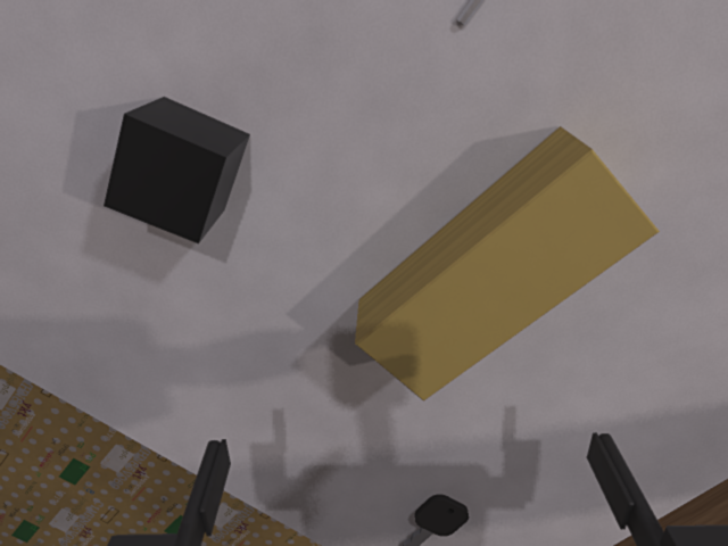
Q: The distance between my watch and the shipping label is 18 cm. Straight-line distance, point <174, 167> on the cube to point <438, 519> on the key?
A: approximately 22.2 cm
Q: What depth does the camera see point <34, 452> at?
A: approximately 119.8 cm
